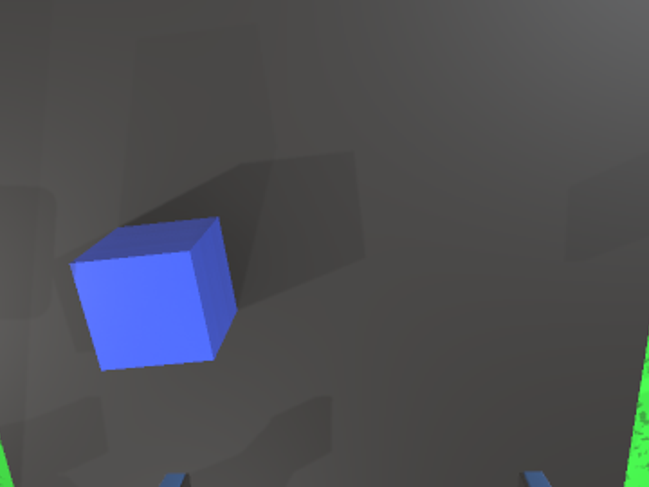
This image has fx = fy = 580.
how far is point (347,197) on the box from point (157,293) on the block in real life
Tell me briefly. Roughly 6 centimetres.
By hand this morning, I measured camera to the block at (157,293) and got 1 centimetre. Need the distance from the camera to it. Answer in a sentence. Roughly 15.1 centimetres. The 1 centimetre figure must have the wrong number or unit.
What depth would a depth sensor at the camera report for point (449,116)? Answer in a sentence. The camera is 16.2 centimetres from point (449,116).
